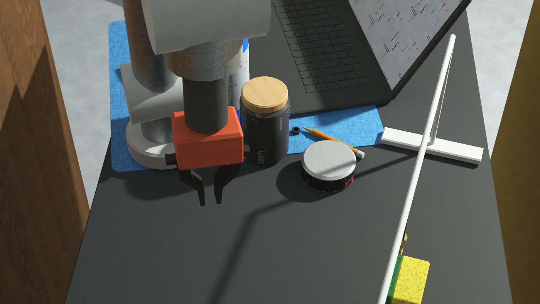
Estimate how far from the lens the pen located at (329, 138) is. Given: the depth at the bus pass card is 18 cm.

135.2 cm.

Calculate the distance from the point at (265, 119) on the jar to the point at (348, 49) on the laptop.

32.4 cm.

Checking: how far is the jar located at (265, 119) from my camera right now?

124.8 cm.

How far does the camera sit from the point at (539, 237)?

157.5 cm.

